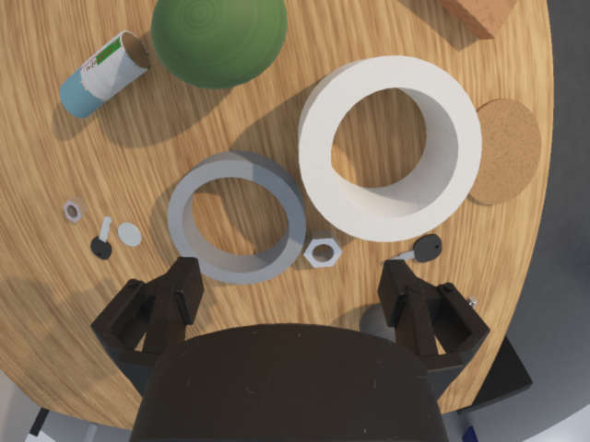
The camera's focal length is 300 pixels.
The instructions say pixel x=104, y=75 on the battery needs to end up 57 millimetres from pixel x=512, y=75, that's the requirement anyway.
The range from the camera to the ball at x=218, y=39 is 109 millimetres.
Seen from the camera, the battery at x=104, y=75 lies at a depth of 145 millimetres.
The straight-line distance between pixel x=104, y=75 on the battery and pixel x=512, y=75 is 286 millimetres.
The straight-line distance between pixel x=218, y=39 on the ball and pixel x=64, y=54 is 164 millimetres.
